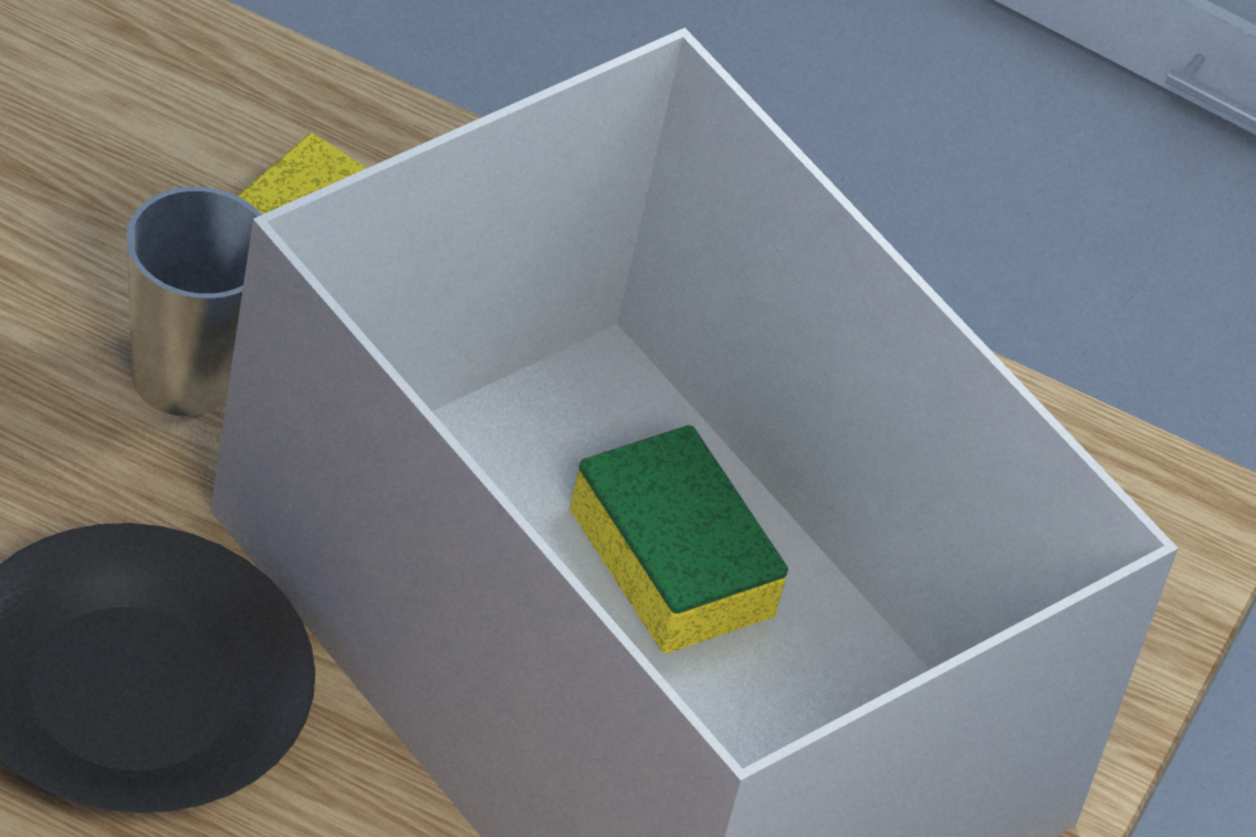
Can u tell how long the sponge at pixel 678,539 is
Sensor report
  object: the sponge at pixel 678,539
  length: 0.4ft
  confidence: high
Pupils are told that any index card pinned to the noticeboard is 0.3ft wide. 0.4ft.
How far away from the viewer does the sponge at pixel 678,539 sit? Approx. 9.7ft.
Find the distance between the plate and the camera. Approx. 9.5ft.
